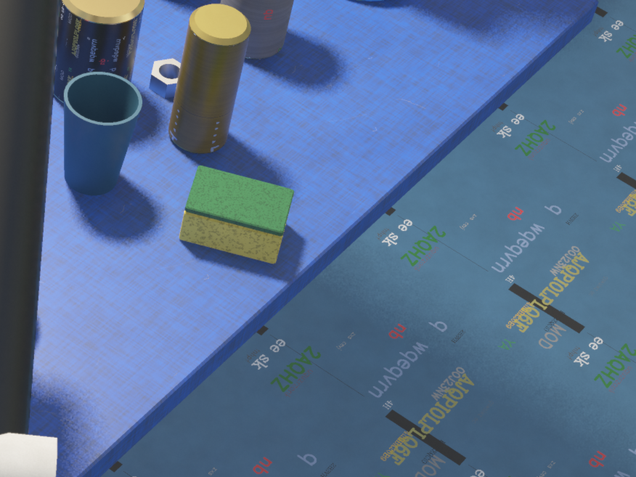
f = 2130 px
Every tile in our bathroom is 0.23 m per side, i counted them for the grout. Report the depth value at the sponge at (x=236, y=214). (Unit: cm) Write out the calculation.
Actual size ≈ 8.5 cm
Endpoints: (186, 201), (284, 227)
Apparent size = √((284 - 186)² + (227 - 201)²) = 101 px
Distance = focal length × actual size / apparent size = 2130 × 8.5 / 101 = 179.3 cm
